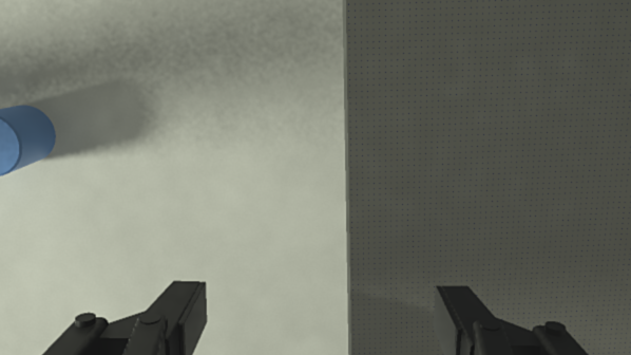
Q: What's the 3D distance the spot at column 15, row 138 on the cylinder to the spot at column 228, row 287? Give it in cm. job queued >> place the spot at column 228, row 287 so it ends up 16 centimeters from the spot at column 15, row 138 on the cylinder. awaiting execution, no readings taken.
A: 13.9
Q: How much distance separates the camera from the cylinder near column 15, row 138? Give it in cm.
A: 26.4
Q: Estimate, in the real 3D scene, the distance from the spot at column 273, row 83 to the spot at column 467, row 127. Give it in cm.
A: 100.5
